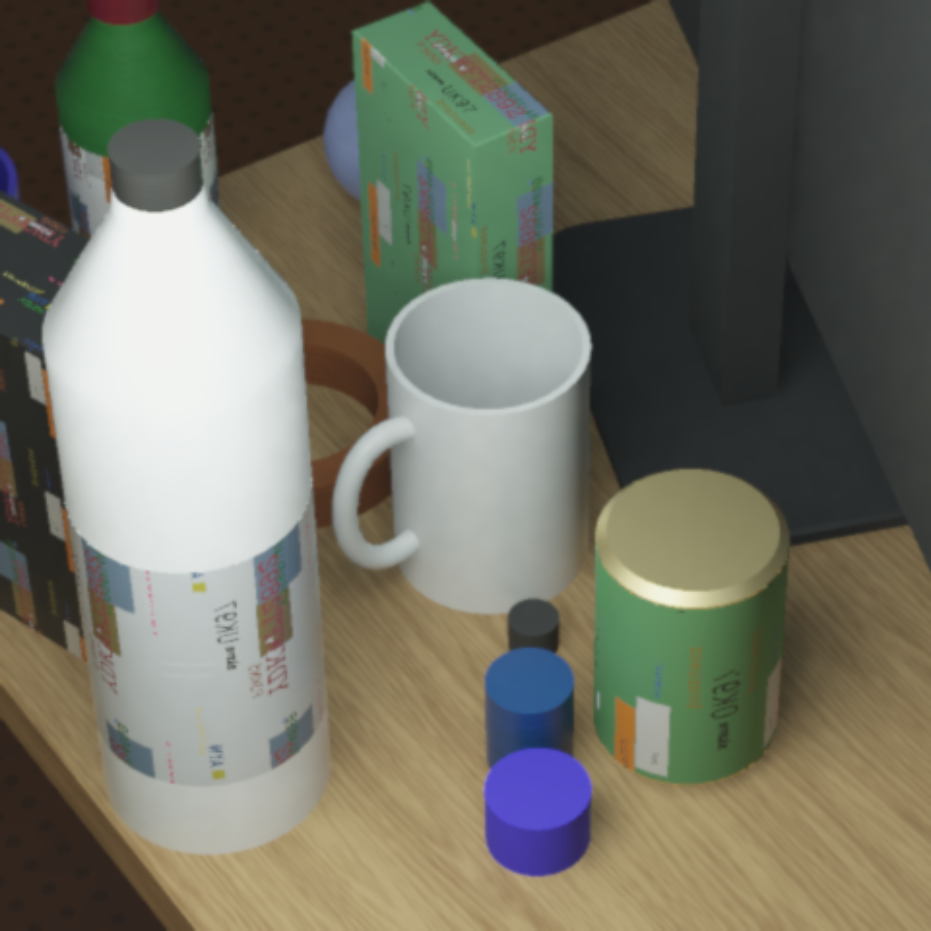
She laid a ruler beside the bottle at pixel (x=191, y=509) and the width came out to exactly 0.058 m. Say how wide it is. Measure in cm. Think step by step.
Physical size = 5.8 cm (your figure)
There's nothing to calculate: the width is 5.8 cm.
